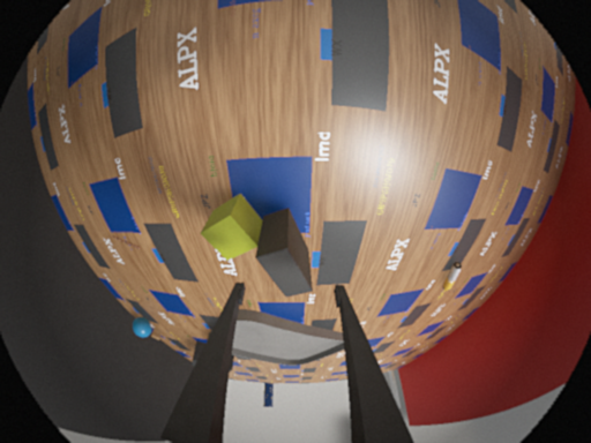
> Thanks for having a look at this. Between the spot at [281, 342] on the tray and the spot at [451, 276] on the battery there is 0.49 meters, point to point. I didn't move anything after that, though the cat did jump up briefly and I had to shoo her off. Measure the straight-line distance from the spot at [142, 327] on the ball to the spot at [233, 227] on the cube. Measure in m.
approx. 0.605 meters
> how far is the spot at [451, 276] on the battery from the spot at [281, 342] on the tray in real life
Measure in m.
0.49 meters
